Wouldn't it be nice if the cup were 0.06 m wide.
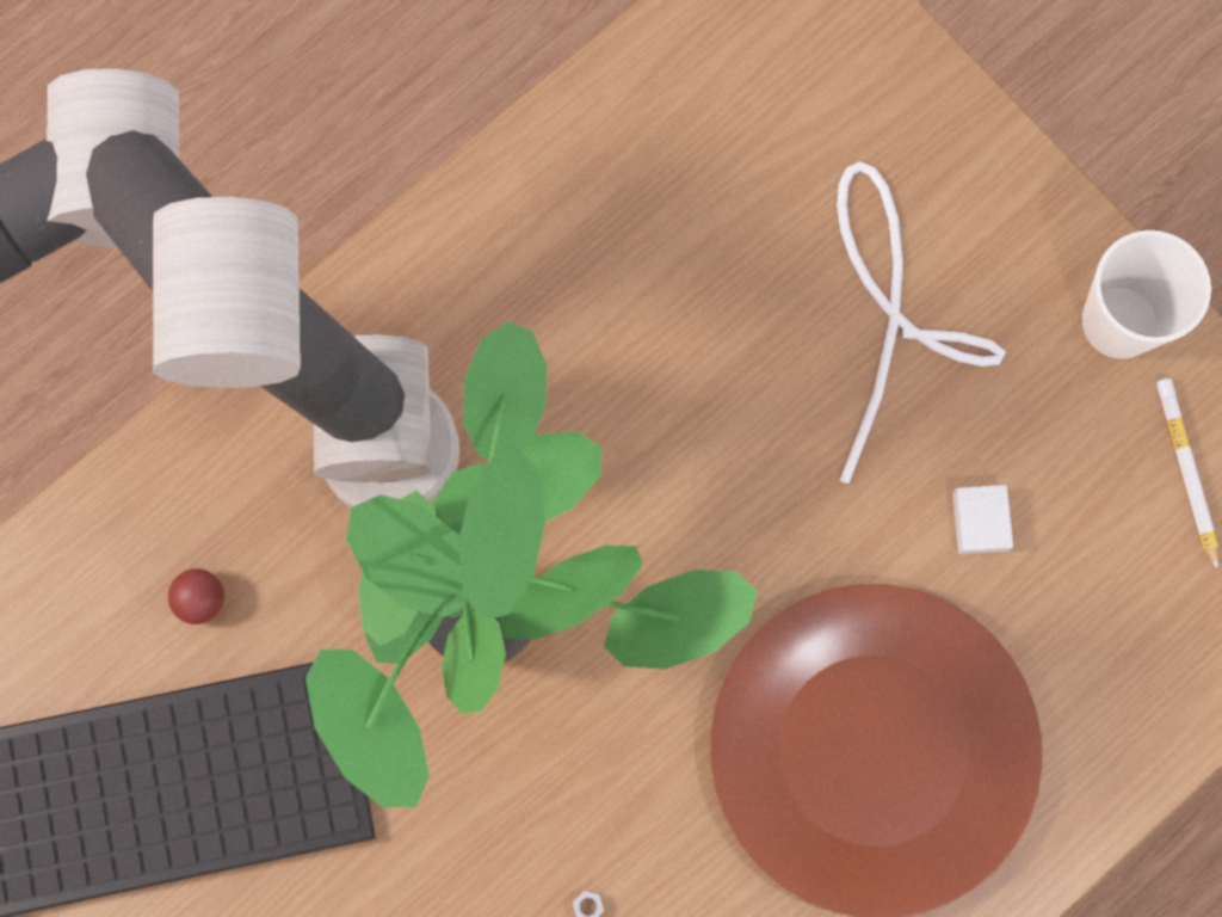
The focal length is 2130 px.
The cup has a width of 0.09 m.
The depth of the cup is 1.57 m.
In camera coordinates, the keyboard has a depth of 1.48 m.
